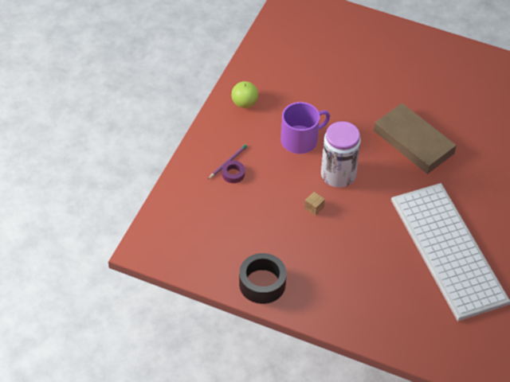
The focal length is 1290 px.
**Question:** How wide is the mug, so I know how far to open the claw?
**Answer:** 0.3 feet.

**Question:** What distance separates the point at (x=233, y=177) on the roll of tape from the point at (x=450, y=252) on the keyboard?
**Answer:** 1.8 feet.

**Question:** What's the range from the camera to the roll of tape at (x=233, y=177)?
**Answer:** 10 feet.

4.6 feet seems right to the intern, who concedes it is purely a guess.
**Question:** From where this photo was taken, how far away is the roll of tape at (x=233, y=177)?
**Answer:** 10 feet.

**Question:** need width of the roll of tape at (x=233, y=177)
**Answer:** 0.2 feet.

